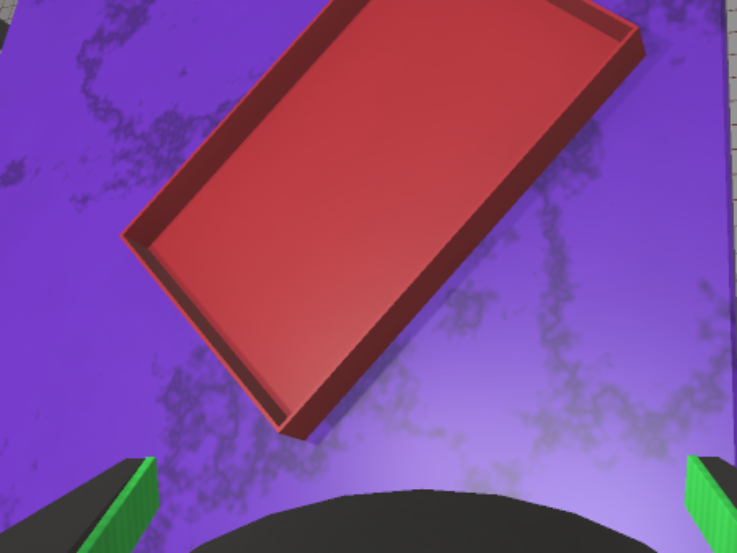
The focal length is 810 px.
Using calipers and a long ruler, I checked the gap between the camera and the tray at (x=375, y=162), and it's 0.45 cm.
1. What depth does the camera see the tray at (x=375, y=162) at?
0.45 cm can't be right. It looks like about 0.453 m.
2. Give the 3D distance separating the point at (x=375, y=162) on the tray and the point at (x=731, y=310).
0.204 m
